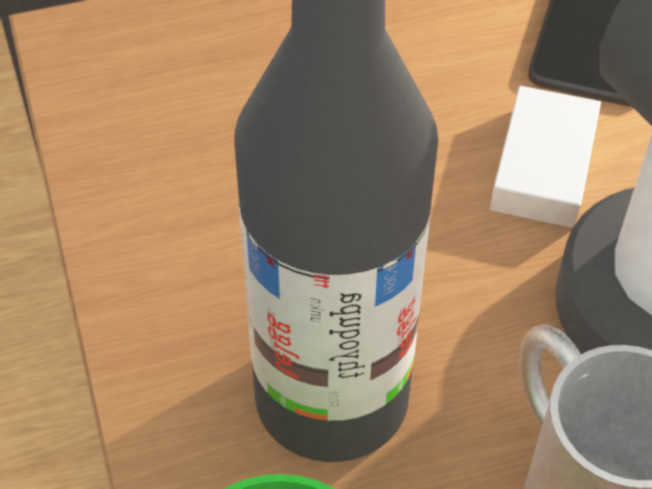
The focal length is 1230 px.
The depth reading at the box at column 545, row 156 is 672 millimetres.
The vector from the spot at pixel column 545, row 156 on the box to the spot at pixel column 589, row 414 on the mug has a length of 173 millimetres.
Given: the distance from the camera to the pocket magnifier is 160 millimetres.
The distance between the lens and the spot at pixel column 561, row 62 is 735 millimetres.
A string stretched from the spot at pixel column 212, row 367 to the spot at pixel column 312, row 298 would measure 152 millimetres.
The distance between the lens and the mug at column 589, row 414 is 551 millimetres.
